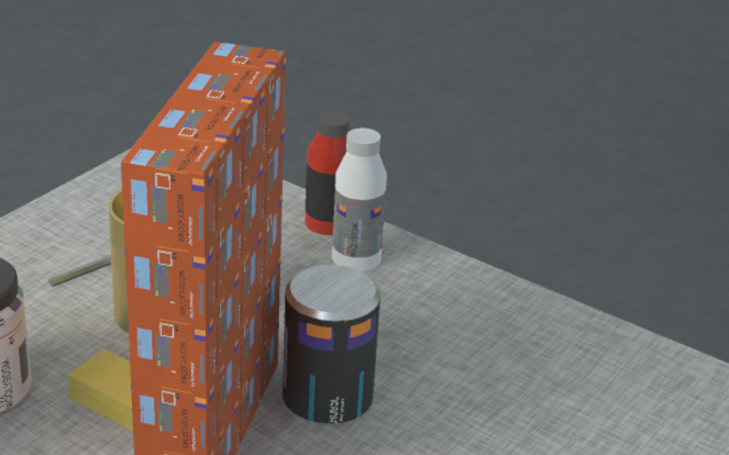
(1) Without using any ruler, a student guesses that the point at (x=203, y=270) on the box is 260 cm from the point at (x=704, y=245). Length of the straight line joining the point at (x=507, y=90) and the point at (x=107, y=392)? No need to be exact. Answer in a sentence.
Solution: Measured in 3D, the distance from the point at (x=507, y=90) to the point at (x=107, y=392) is 244 cm.
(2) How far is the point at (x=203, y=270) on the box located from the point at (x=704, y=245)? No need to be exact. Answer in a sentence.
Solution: The Euclidean distance from the point at (x=203, y=270) on the box to the point at (x=704, y=245) measures 211 cm.
